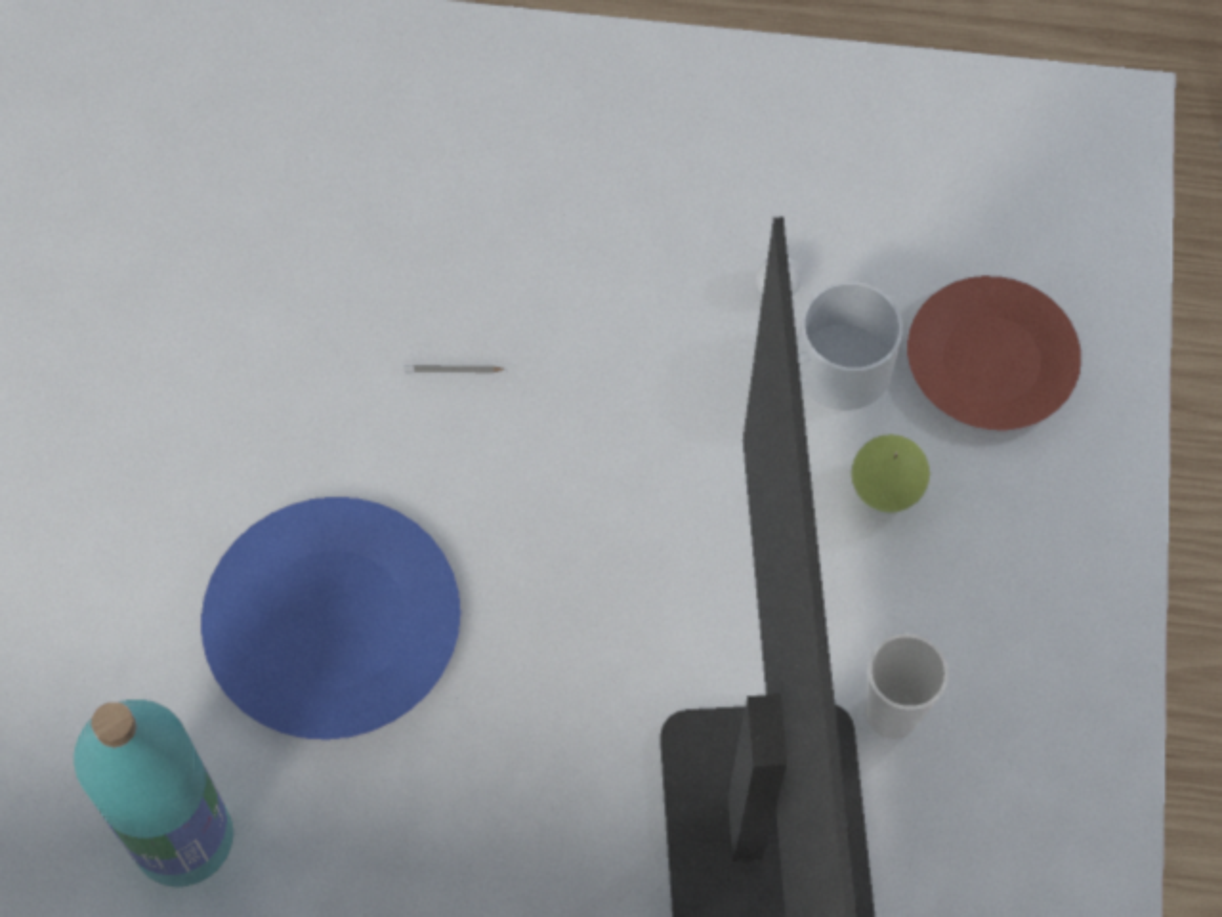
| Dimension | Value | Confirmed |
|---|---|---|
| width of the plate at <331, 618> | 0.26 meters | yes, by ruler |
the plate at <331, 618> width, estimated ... 0.26 meters
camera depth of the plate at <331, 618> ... 2.31 meters
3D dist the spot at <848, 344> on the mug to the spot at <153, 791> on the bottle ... 0.91 meters
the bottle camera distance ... 1.95 meters
